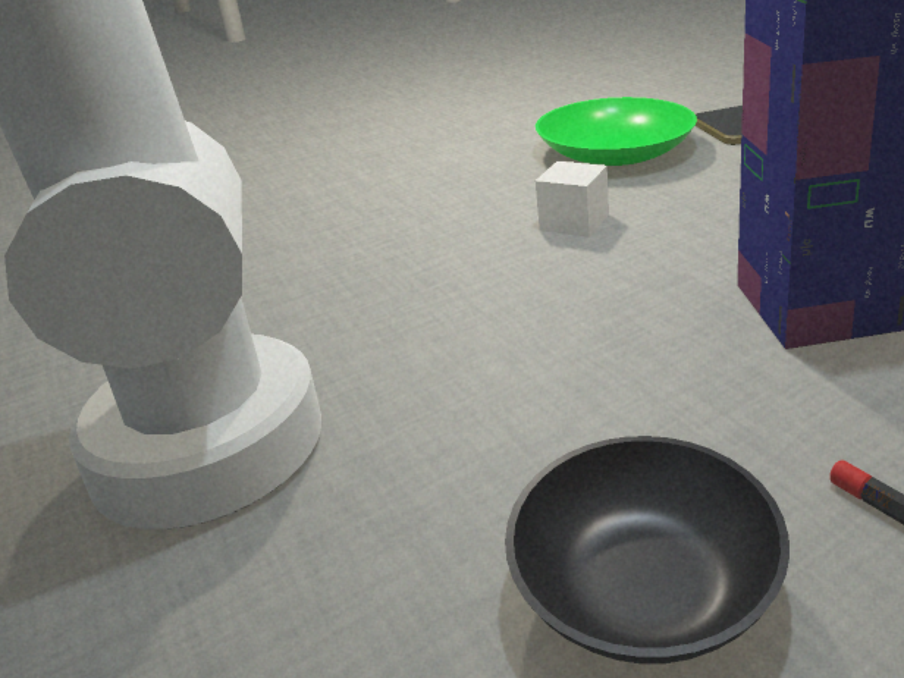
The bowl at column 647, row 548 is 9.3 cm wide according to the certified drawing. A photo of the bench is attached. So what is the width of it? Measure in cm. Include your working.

Actual size ≈ 9.3 cm (from the question)
There's nothing to calculate: the width is 9.3 cm.
